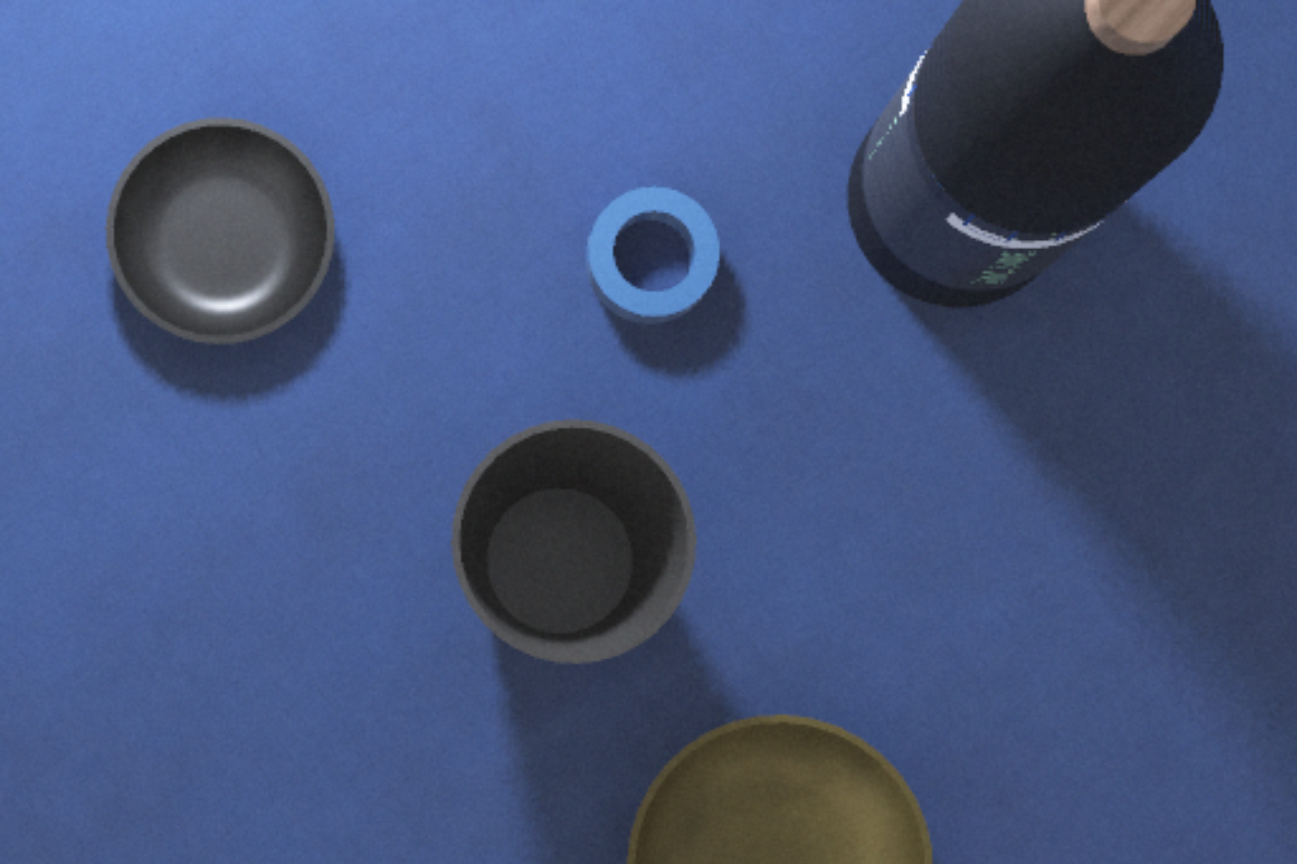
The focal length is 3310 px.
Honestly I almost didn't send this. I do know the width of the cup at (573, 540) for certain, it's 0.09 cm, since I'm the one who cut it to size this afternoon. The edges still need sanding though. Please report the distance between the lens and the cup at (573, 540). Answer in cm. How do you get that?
0.09 cm can't be right, so I'll go by the picture.
Physical size ≈ 9.0 cm
Endpoints: (452, 542), (695, 542)
Size in pixels = 695 − 452 = 243 px
Depth = focal length × physical size / size in pixels = 3310 × 9.0 / 243 = 122.6 cm
